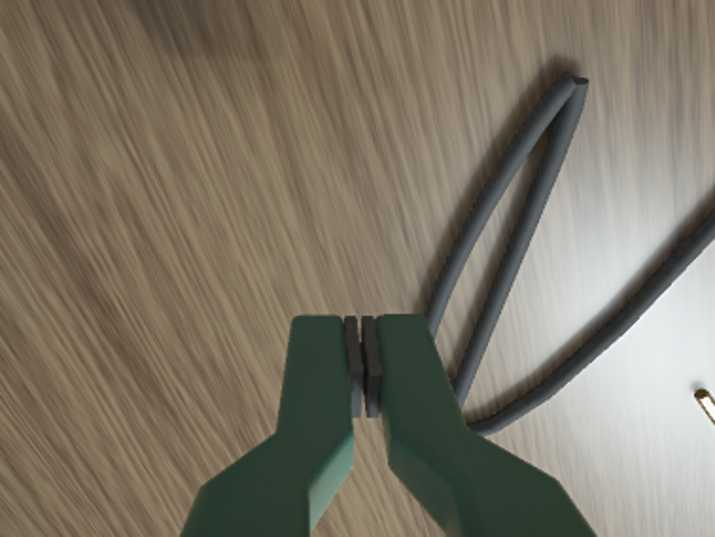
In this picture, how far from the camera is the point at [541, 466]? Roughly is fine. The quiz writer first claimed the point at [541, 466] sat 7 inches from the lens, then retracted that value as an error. 8 inches
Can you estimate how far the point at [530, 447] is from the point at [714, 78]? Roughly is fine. 4 inches
